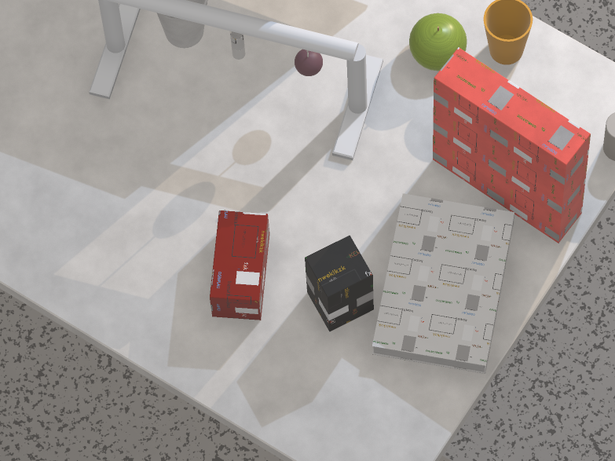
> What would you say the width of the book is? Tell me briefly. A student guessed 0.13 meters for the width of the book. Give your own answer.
The book: about 0.16 meters.
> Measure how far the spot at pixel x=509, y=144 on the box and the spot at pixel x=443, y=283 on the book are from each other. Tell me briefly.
roughly 0.24 meters
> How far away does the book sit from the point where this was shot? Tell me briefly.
Its depth is about 4.88 meters.
